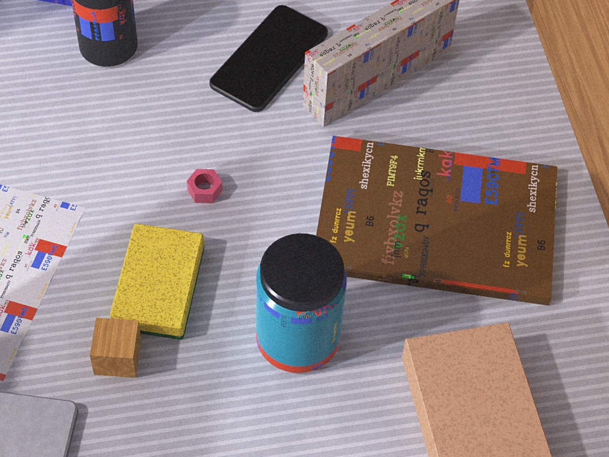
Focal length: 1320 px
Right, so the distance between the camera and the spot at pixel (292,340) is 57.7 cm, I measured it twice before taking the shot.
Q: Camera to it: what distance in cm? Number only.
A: 57.7
